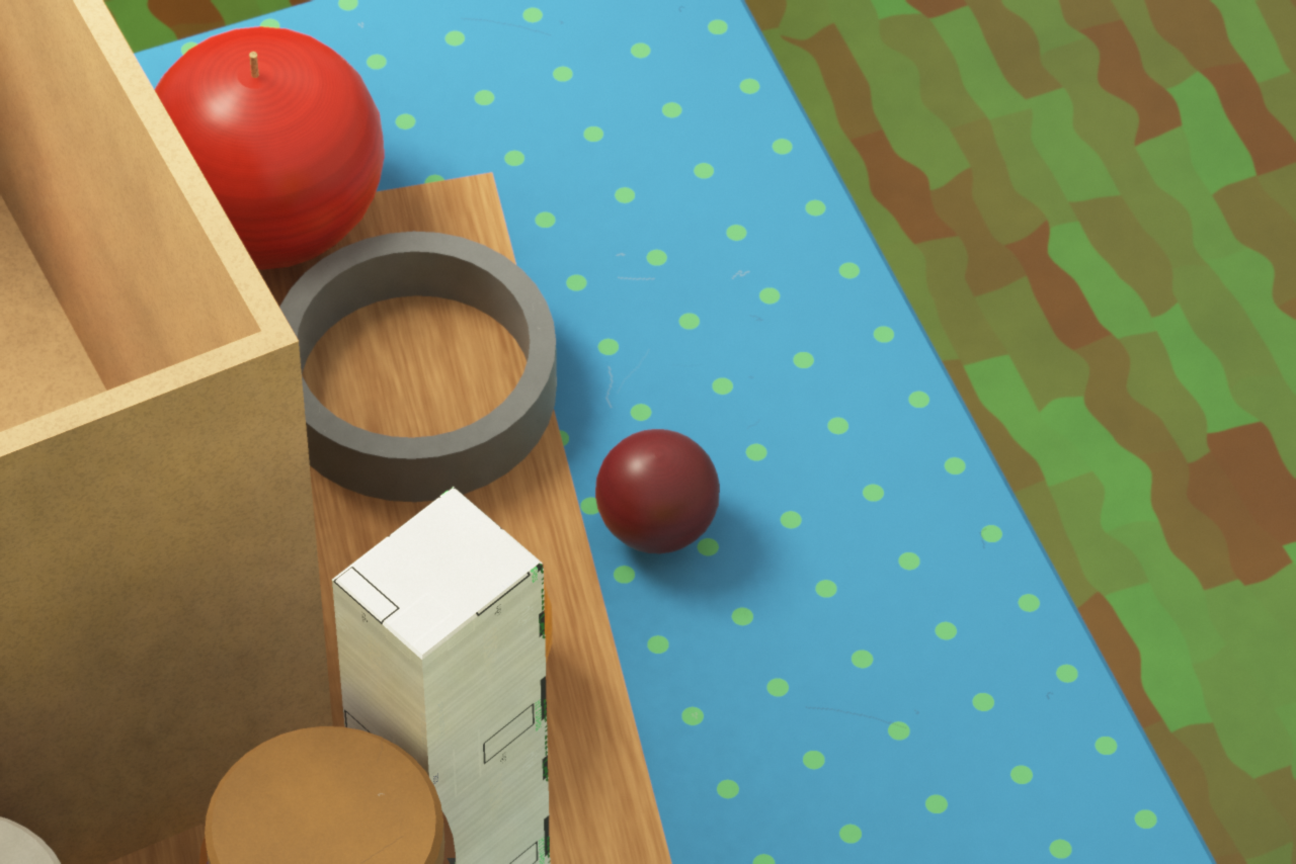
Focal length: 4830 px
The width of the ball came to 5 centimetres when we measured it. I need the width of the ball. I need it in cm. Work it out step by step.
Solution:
Physical size = 5.0 cm (as stated)
So the width is 5.0 cm.
